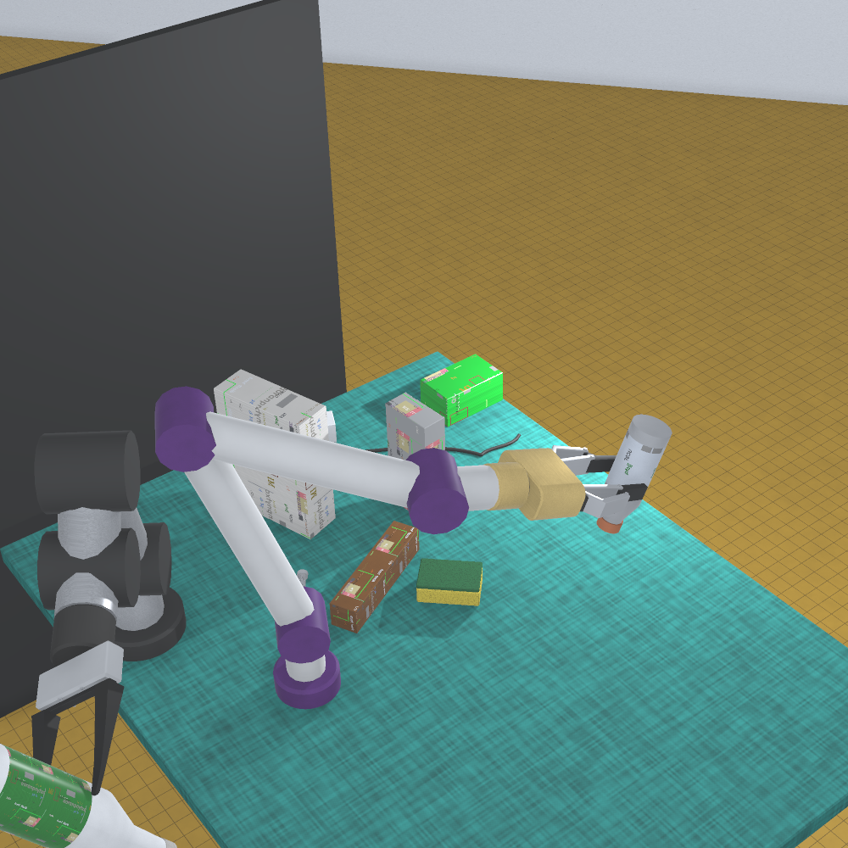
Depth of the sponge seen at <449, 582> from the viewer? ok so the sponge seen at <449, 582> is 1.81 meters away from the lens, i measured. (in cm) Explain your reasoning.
Distance = 181.0 cm (given)
Answer: 181.0 cm
